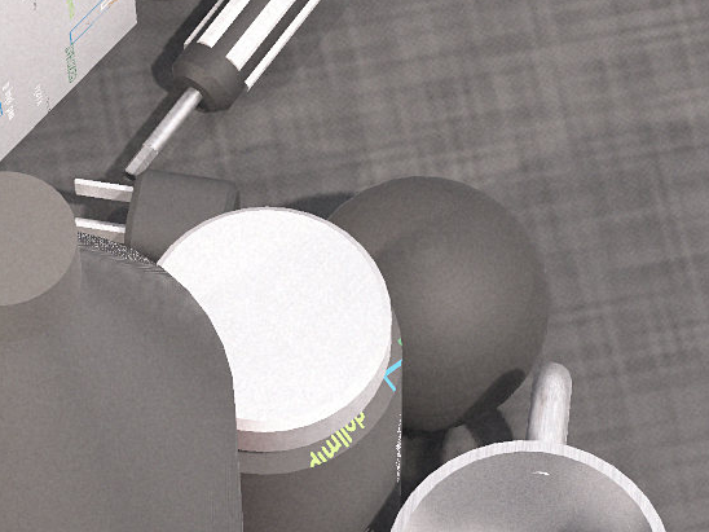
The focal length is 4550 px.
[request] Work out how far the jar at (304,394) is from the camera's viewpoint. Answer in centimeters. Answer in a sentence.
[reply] The jar at (304,394) has a depth from the camera of 107 cm.
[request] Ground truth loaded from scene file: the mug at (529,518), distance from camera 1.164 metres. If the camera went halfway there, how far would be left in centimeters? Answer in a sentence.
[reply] That would be 58.2 cm.
